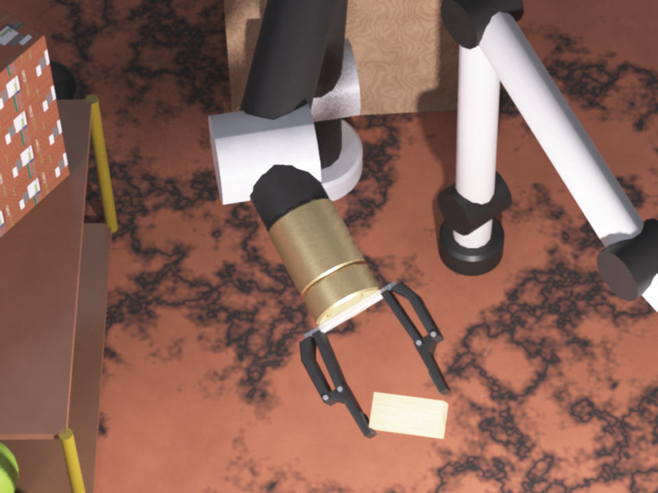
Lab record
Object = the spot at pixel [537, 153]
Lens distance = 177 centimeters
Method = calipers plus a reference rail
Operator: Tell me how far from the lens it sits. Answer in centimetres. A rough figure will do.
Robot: 177
